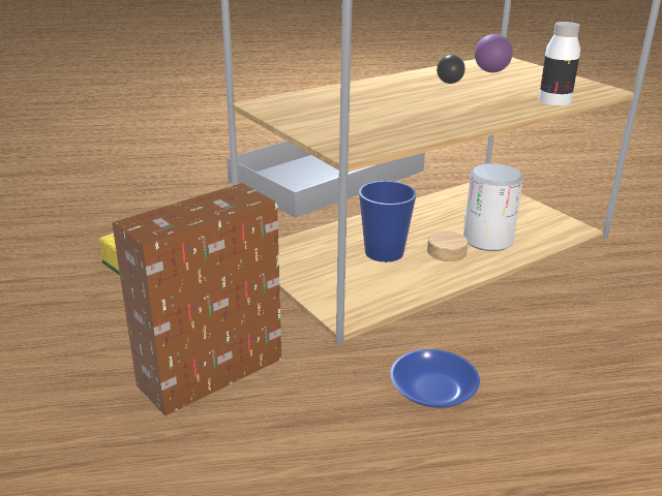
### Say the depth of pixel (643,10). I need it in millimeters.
Roughly 2733 millimetres.

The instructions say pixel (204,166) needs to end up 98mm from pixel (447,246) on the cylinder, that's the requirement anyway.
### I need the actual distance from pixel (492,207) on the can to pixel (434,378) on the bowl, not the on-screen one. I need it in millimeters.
Around 314 millimetres.

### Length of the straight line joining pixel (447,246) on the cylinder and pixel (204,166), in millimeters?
Roughly 531 millimetres in a straight line.

